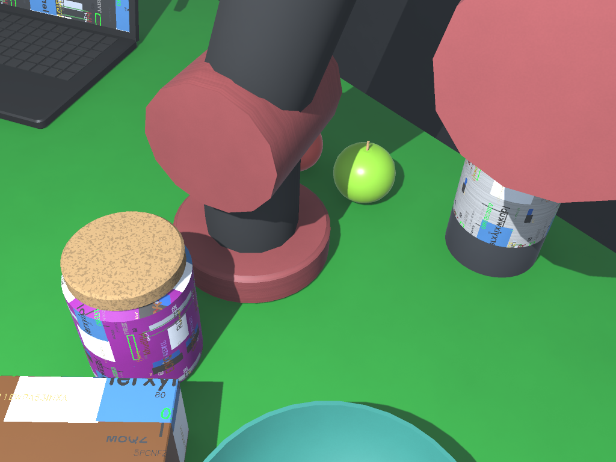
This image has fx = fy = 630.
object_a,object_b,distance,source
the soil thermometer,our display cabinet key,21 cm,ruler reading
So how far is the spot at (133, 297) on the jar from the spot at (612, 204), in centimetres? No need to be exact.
~49 cm.
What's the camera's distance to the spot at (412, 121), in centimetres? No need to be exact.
~82 cm.
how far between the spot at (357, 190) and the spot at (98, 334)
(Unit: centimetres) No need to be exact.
~29 cm.
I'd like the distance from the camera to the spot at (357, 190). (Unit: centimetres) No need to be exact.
~61 cm.
